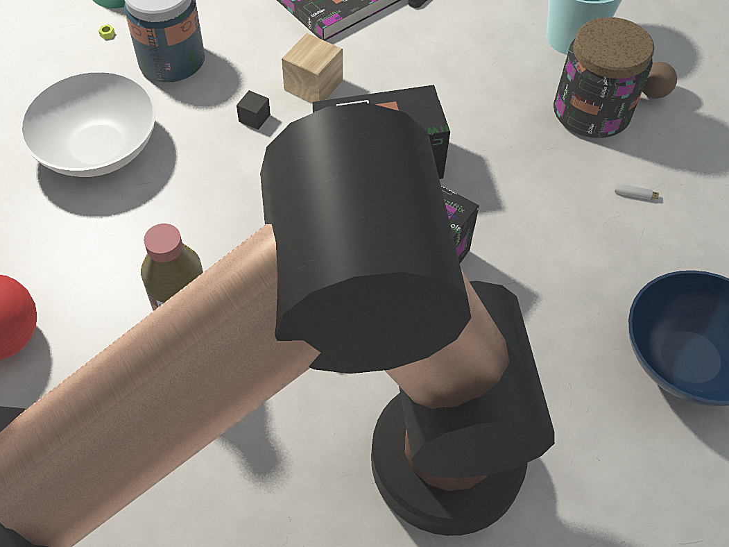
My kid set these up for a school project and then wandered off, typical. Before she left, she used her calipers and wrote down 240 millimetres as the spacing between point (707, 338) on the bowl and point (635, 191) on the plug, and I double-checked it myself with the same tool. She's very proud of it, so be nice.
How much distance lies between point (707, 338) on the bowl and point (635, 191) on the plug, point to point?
Straight line: 240 millimetres.

